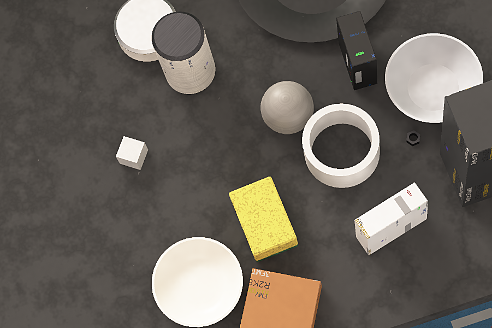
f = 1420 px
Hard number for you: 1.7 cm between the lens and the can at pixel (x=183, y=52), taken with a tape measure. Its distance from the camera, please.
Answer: About 1.74 meters, going by the photo. Is 1.7 cm a typo?
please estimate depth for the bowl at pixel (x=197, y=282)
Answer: 1.76 meters
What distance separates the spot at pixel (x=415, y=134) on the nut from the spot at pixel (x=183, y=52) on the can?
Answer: 0.31 meters
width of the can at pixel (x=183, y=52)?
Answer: 0.06 meters
